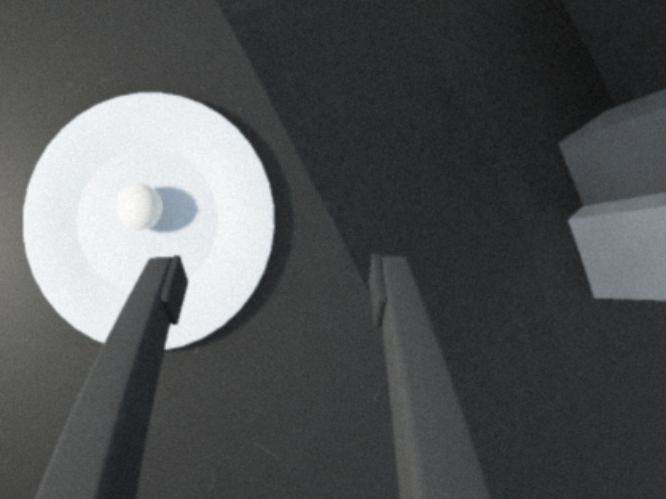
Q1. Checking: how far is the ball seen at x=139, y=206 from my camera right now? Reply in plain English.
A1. Roughly 30.7 cm from the viewpoint.

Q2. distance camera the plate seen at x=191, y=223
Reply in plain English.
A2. Somewhere near 35.8 cm.

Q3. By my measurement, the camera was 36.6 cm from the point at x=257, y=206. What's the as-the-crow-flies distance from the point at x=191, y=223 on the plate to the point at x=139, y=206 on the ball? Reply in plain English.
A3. Straight line: 5.9 cm.

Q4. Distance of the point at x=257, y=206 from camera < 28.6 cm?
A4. no

